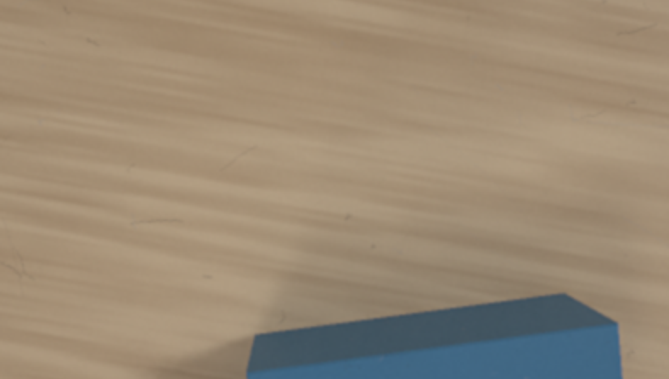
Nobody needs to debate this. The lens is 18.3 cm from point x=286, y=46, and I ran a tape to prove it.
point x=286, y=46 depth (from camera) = 18.3 cm
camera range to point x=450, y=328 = 17 cm
